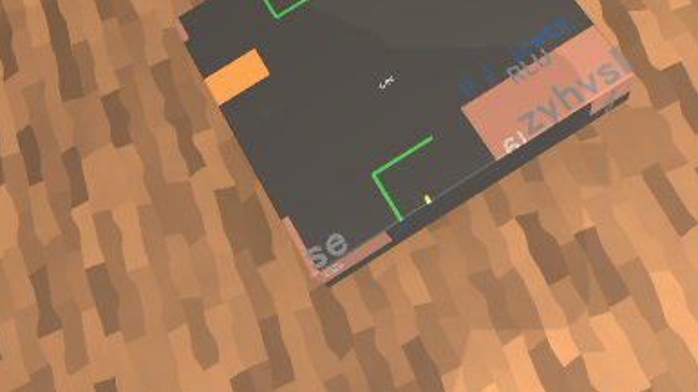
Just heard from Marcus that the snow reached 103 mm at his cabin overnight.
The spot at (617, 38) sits 355 mm from the camera.
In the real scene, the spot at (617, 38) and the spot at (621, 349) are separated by 142 mm, point to point.
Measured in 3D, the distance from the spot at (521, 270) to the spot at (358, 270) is 72 mm.
